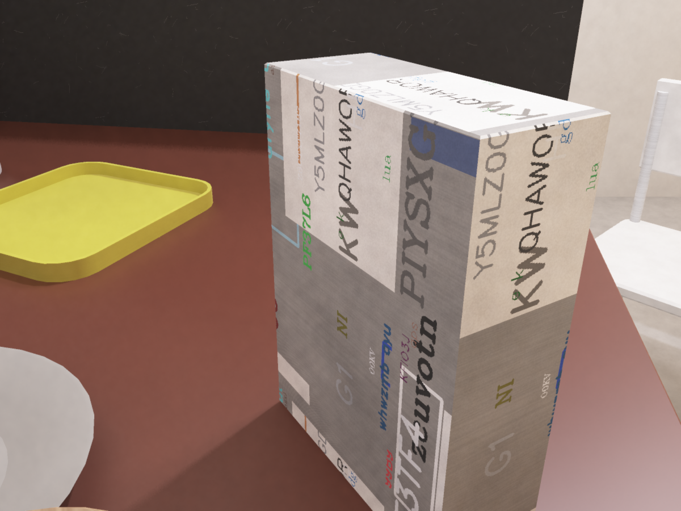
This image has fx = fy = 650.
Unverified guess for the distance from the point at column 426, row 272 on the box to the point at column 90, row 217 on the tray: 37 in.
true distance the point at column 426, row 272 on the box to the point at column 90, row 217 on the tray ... 19 in
